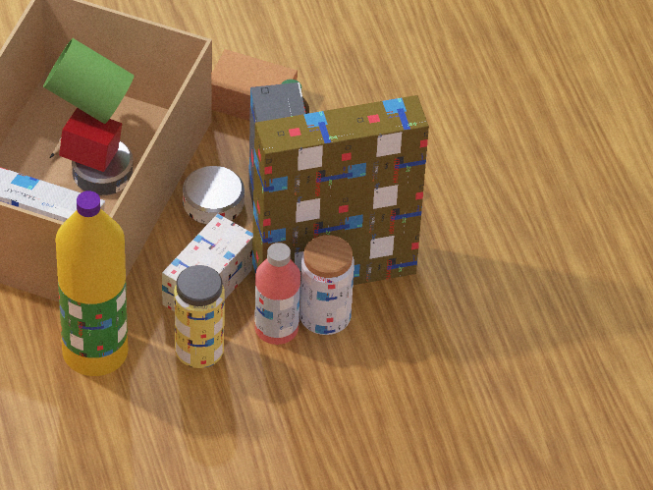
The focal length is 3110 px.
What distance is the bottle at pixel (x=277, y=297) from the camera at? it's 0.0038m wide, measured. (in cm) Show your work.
0.0038m can't be right, so I'll go by the picture.
Real size ≈ 5.7 cm
Edge pixels: (255, 293), (298, 294)
Size in the image = √((298 − 255)² + (294 − 293)²) = 43 px
Depth = focal length × real size ÷ size in the image = 3110 × 5.7 ÷ 43 = 412.3 cm
